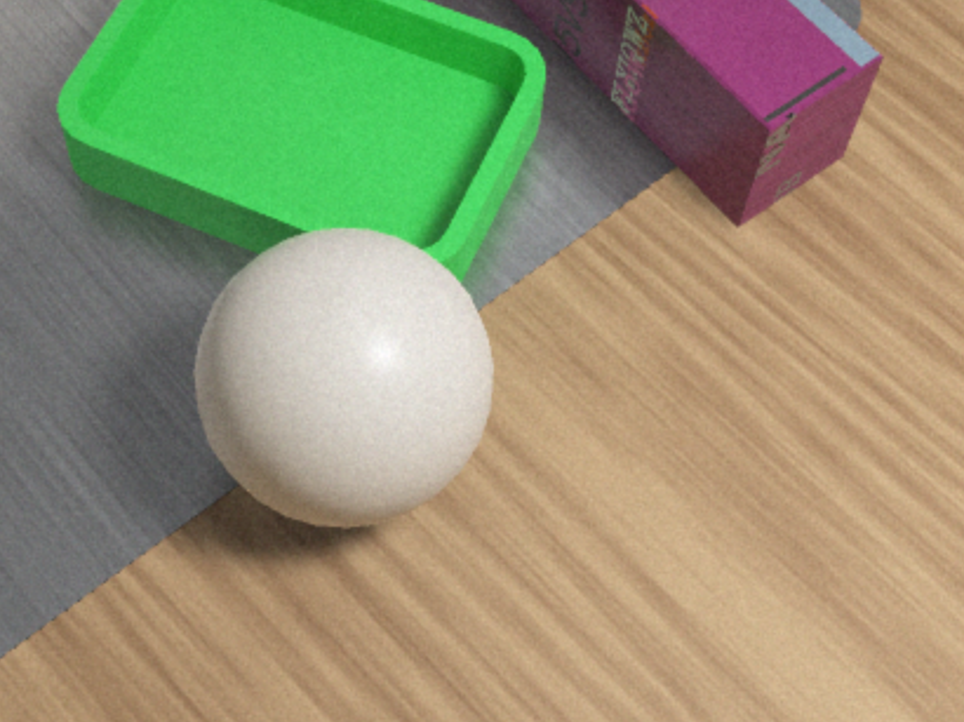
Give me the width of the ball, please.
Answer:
2.5 inches
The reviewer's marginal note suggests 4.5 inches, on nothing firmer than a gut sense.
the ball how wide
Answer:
2.5 inches
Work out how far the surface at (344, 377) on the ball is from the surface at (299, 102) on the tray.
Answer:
5.1 inches
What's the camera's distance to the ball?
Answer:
14.5 inches
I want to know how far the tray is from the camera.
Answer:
18.8 inches
